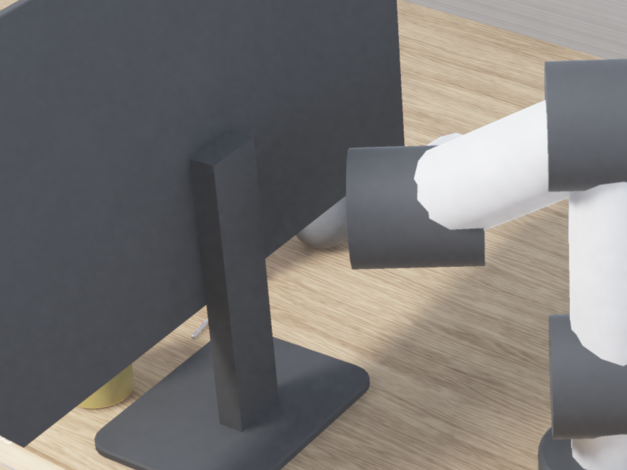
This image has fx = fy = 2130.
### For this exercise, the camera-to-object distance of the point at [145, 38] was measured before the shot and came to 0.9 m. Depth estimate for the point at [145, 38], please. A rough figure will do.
According to the information above, 0.9 m.

